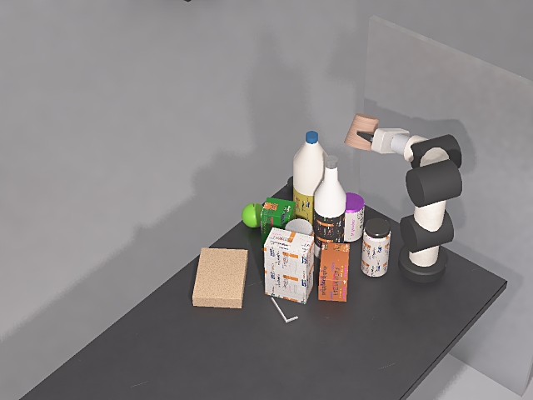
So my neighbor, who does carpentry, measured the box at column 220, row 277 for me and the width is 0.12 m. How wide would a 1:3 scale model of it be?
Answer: 0.04 m
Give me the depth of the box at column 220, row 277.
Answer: 2.44 m
